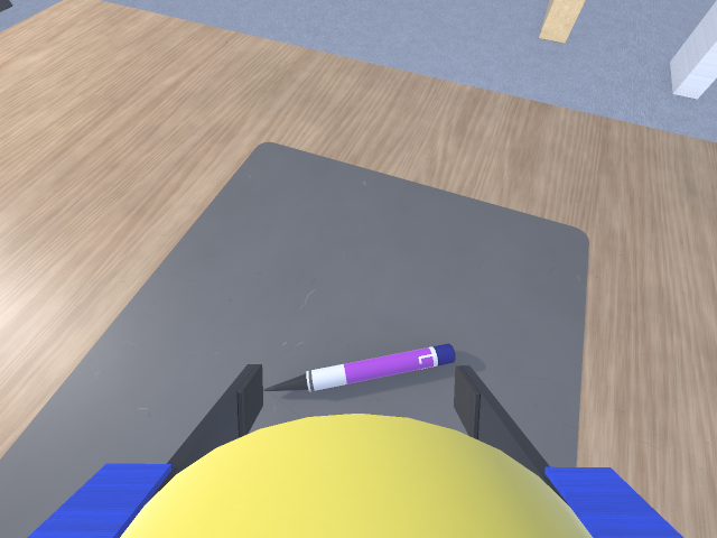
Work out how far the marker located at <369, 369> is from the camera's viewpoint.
around 236 mm
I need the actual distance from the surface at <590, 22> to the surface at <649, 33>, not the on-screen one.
around 312 mm
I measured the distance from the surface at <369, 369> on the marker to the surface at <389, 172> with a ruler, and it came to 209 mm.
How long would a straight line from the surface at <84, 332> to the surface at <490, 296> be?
around 321 mm
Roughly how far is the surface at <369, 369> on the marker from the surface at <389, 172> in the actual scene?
209 mm
